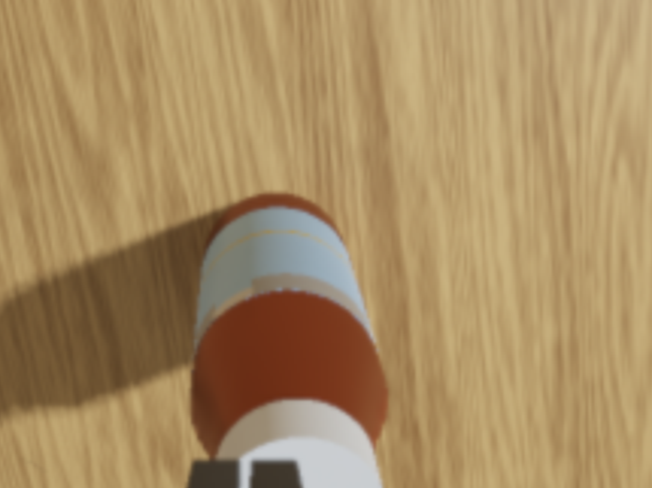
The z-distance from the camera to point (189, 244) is 10.9 in.
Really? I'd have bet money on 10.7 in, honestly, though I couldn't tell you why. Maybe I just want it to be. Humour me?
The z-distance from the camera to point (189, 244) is 10.9 in.
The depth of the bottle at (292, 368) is 7.2 in.
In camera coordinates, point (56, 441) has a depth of 11.7 in.
